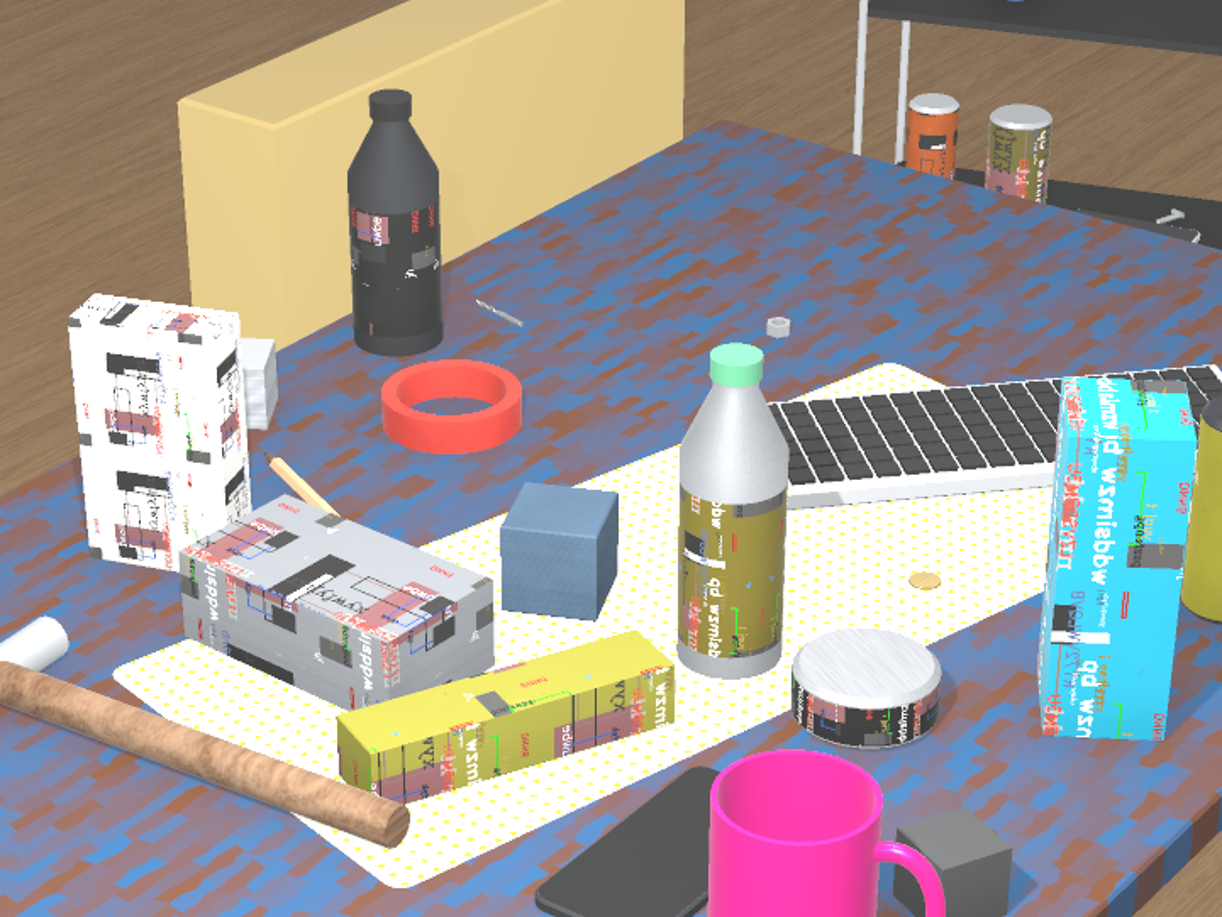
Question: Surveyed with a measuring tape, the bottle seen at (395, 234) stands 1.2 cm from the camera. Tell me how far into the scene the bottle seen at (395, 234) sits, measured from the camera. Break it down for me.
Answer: 1.2 cm can't be right, so I'll go by the picture.
Physical size ≈ 6.3 cm
Edge pixels: (350, 224), (440, 220)
Size in pixels = √((440 − 350)² + (224 − 220)²) = 90 px
Focal length ≈ 3070 px
Distance from the camera = focal length × physical size / size in pixels = 3070 × 6.3 / 90 = 214.9 cm
